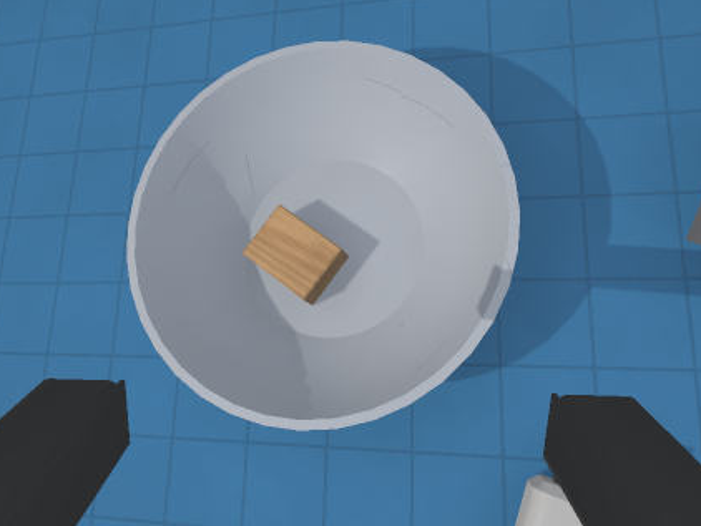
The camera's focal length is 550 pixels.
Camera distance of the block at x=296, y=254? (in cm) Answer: Approx. 19.6 cm
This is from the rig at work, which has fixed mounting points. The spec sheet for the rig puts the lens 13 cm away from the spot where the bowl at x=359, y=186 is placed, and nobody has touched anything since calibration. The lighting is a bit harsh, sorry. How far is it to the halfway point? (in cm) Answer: 6.5 cm
